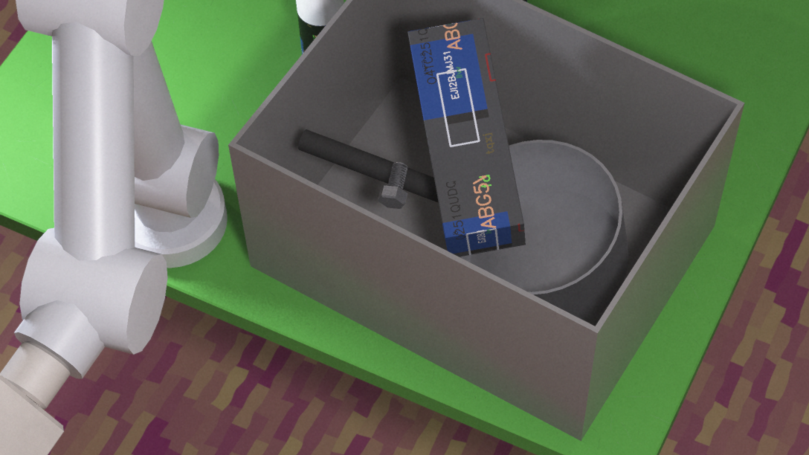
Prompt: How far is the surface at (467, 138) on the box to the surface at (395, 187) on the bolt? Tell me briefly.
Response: 0.09 m or so.

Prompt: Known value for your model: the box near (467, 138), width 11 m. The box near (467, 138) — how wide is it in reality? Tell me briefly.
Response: It looks closer to 0.07 m, so I'd double-check that 11 m.

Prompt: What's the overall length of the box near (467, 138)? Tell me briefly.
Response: Looks like 0.23 m.

